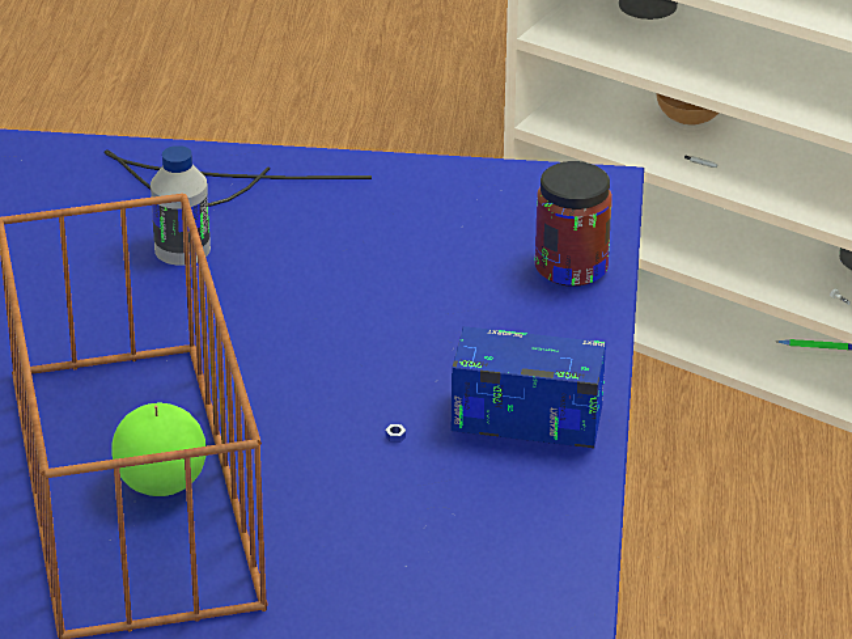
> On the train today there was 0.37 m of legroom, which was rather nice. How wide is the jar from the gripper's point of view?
Roughly 0.07 m
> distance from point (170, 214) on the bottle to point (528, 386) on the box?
Roughly 0.44 m
